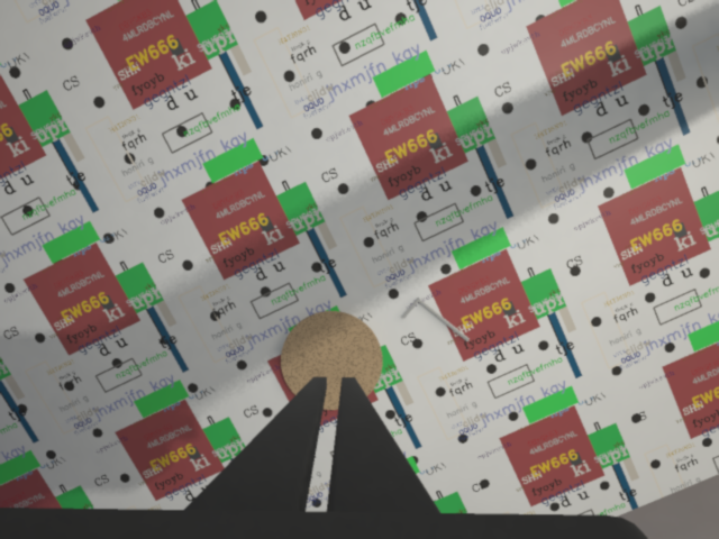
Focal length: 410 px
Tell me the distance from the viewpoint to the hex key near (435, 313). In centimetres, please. 35.1 cm.
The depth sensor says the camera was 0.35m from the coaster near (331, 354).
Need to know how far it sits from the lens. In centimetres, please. 35 cm.
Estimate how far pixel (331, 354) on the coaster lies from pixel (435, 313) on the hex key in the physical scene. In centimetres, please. 9.4 cm.
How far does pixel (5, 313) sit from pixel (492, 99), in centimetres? 44.1 cm.
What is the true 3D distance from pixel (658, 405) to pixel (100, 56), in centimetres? 54.4 cm.
